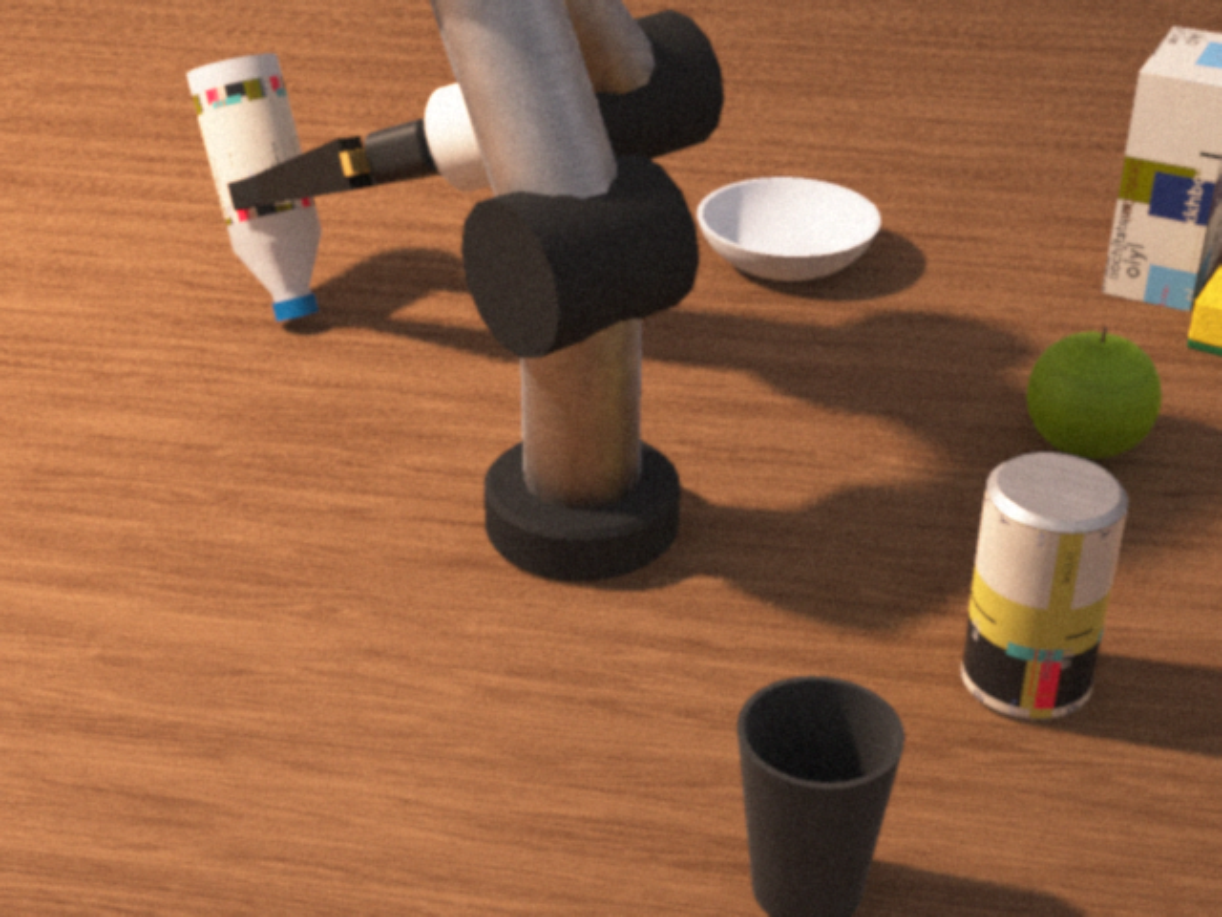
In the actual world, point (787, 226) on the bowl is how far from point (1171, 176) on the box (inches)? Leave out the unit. 11.2
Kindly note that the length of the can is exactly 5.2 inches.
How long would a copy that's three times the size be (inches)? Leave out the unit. 15.6
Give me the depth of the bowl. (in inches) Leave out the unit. 52.4
